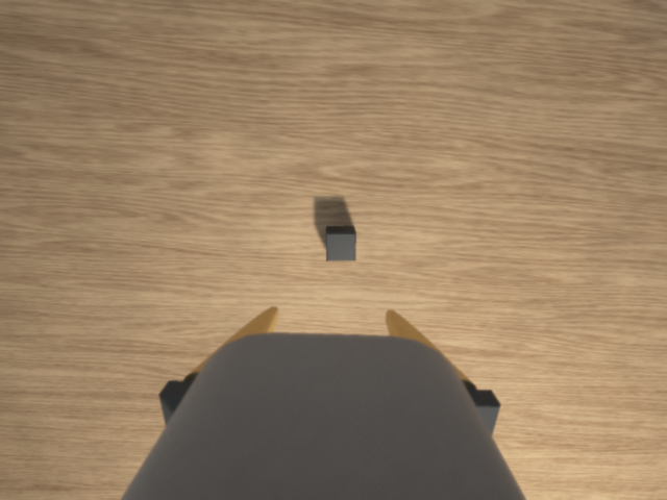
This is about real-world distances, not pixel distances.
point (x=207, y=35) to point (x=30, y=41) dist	13.8 centimeters.
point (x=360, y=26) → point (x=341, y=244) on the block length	17.3 centimeters.
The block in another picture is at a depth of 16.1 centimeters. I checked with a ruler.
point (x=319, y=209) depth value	27 centimeters.
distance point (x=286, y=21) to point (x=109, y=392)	42.6 centimeters.
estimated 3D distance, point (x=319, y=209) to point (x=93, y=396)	34.8 centimeters.
